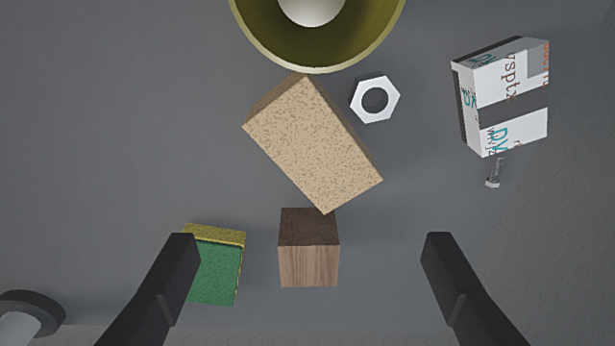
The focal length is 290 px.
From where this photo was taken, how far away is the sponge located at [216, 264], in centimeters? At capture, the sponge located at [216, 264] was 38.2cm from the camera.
The camera is separated from the sponge located at [216, 264] by 38.2cm.

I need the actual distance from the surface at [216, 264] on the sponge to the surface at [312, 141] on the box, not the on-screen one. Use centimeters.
Going straight from the surface at [216, 264] on the sponge to the surface at [312, 141] on the box covers 23.1cm.

